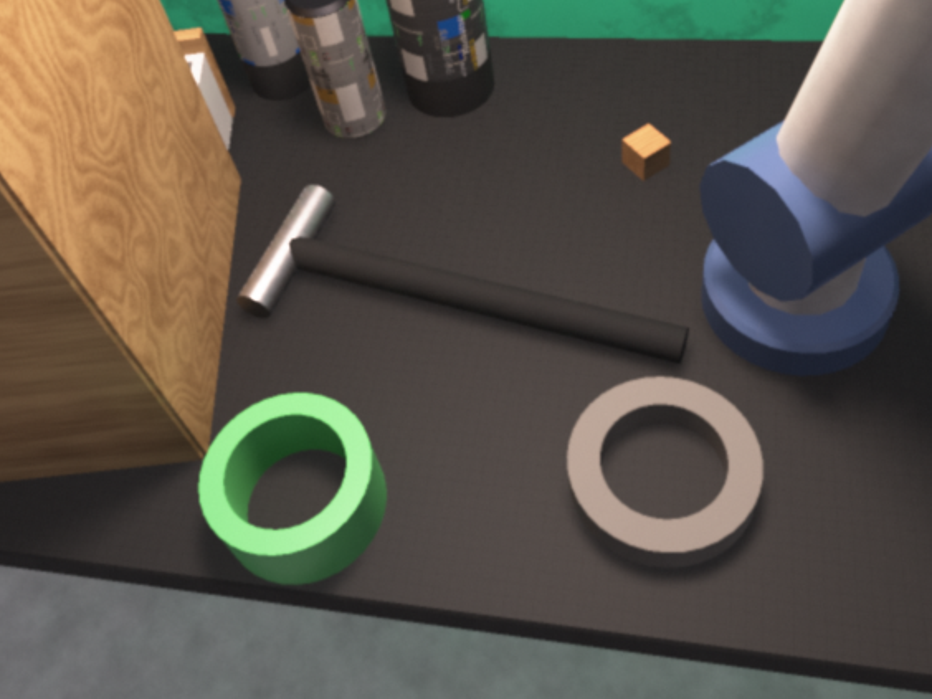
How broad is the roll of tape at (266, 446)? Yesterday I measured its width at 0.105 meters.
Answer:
0.105 meters.
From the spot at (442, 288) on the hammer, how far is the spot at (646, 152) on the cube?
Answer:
~0.196 meters.
